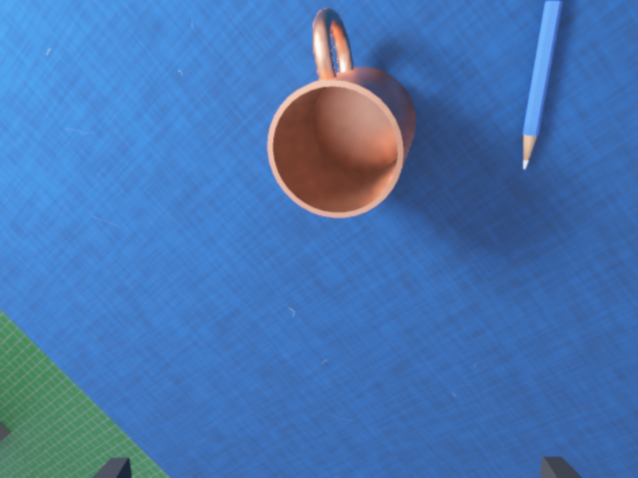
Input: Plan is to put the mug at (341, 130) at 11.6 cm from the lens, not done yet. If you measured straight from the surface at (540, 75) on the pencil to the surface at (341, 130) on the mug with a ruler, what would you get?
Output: 13.3 cm.
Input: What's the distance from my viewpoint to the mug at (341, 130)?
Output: 35.3 cm.
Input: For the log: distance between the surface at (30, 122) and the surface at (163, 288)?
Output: 18.3 cm.
